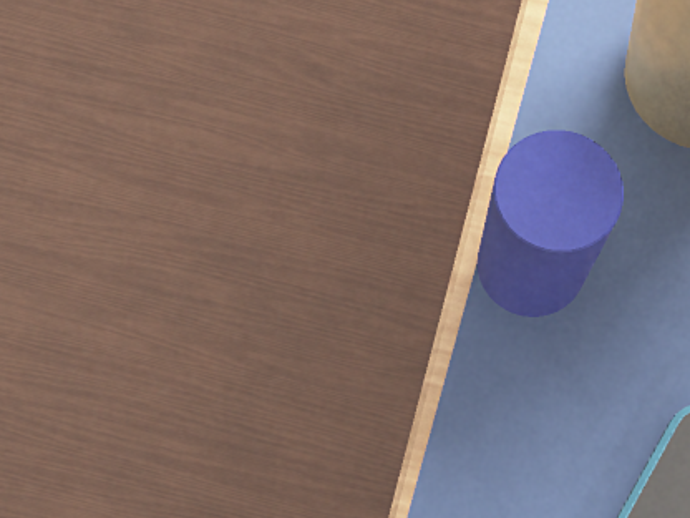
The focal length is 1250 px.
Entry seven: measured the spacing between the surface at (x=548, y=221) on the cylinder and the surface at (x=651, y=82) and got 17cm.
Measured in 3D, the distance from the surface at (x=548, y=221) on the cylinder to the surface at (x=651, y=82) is 17cm.
